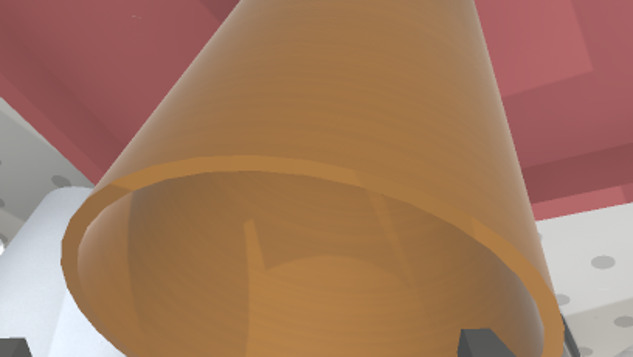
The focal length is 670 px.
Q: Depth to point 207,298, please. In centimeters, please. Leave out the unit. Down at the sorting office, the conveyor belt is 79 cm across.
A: 16
